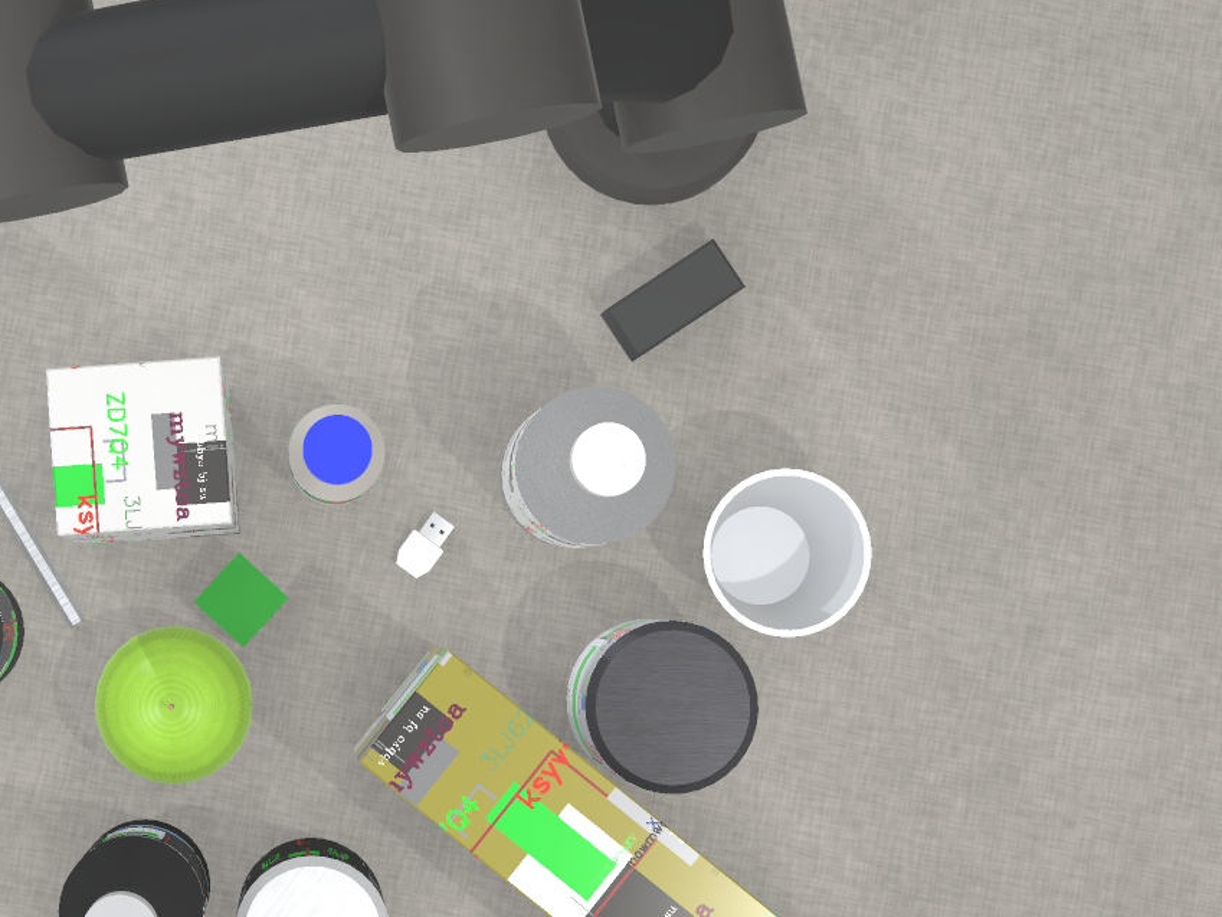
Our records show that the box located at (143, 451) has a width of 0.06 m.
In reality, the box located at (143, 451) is 0.06 m wide.
